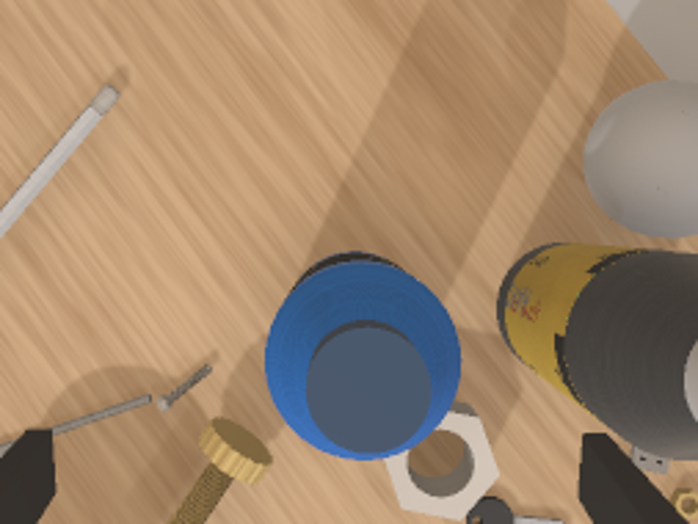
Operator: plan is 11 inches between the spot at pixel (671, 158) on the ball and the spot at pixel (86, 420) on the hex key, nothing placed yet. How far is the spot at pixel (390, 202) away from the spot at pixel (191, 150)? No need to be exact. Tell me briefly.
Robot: roughly 3 inches
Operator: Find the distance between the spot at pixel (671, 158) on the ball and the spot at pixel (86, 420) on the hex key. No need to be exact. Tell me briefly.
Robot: My estimate is 9 inches.
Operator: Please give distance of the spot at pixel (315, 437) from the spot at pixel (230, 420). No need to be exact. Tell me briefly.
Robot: ~4 inches
